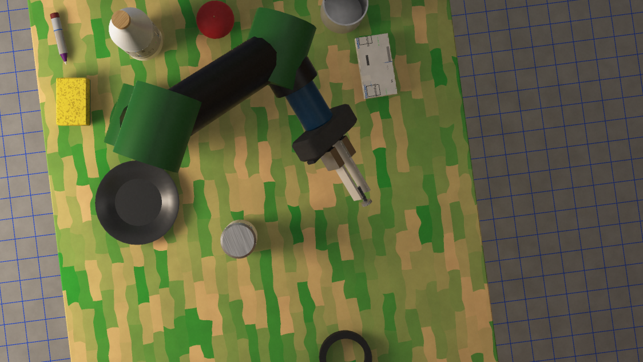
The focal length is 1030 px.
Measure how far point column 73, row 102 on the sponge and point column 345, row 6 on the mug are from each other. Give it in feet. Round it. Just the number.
2
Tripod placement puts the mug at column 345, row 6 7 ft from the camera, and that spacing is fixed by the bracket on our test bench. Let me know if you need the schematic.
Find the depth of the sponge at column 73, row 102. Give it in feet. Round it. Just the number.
7
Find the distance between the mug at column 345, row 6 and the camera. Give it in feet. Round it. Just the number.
7
